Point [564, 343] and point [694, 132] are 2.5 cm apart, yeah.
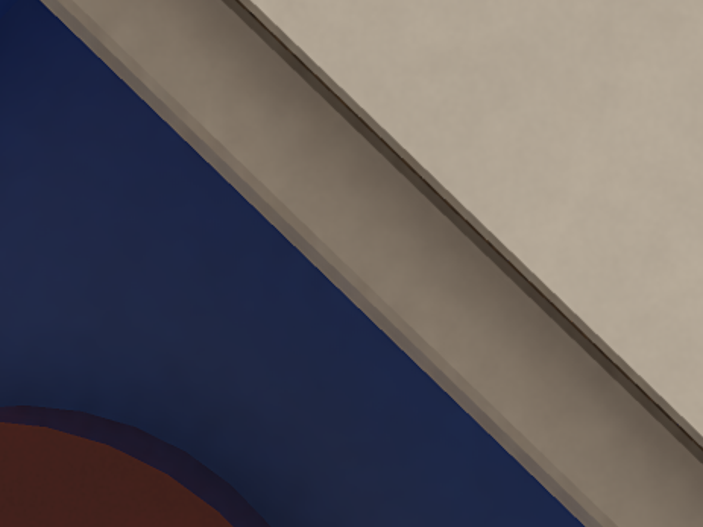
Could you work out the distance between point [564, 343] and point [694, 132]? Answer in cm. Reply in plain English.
The segment joining point [564, 343] and point [694, 132] has a length of 2.5 cm.

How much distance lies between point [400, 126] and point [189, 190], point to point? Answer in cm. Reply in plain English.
As the crow flies, point [400, 126] to point [189, 190] is 17.9 cm.

